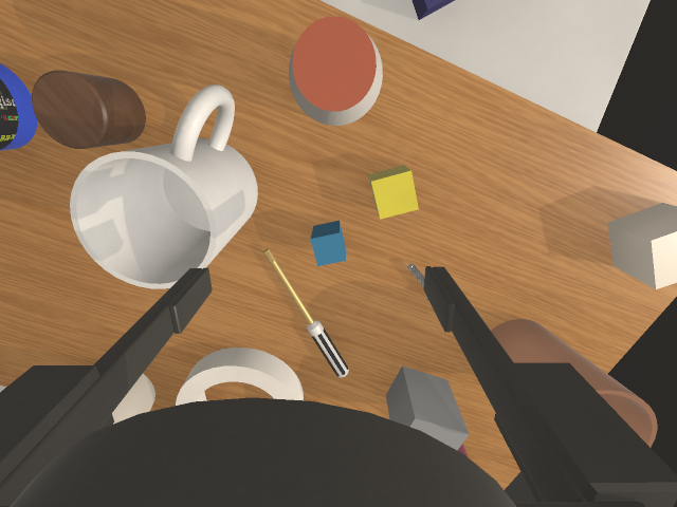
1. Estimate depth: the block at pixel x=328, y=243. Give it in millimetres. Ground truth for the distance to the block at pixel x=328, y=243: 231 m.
About 231 millimeters, going by the photo. Is 231 m a typo?
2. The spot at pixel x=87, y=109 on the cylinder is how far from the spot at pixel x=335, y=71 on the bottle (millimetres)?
Close to 152 millimeters.
